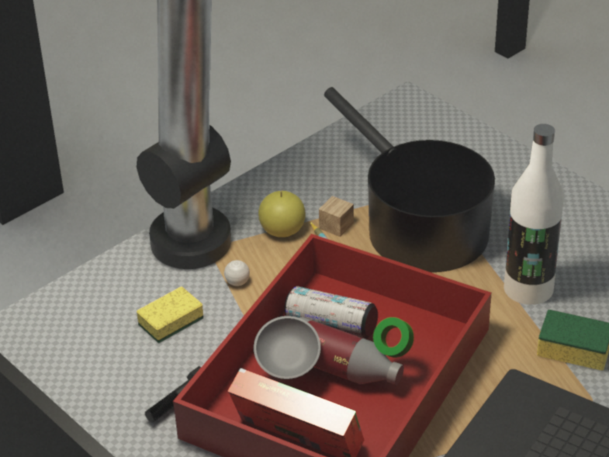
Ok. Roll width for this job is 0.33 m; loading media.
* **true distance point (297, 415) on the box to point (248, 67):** 2.55 m
